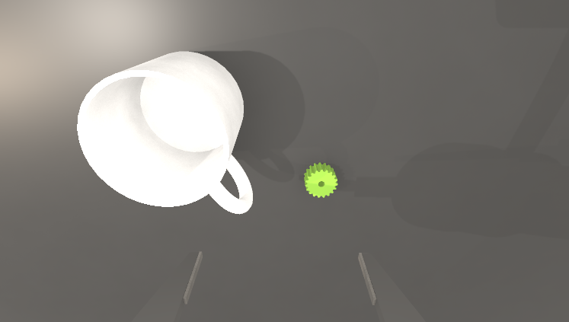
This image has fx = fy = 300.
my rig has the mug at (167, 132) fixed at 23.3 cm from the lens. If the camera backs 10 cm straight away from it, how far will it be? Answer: 33.3 cm
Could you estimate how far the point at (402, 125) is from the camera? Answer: about 23.8 cm
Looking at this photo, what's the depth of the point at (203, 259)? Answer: about 29.7 cm
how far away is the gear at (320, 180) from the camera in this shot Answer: about 24.4 cm
